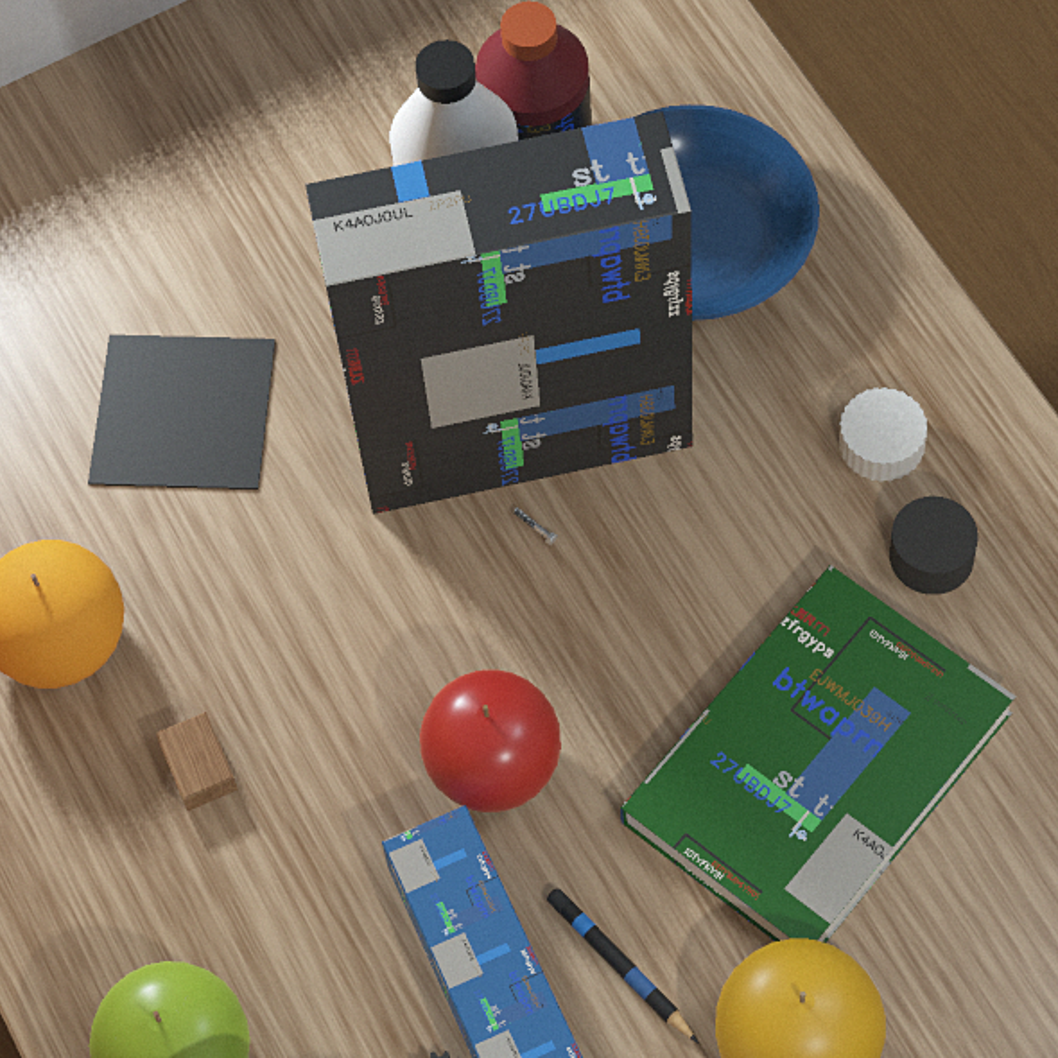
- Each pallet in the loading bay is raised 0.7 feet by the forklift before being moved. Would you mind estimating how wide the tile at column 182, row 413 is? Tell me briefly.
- The width of the tile at column 182, row 413 is 0.3 feet.
